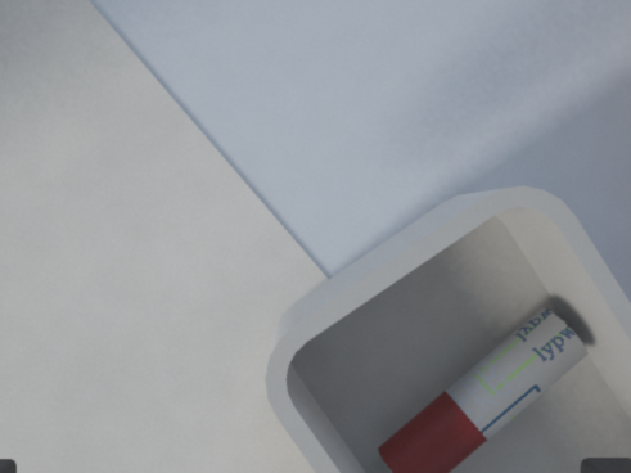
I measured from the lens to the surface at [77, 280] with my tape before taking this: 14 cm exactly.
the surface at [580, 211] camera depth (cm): 14.4
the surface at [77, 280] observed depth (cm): 14
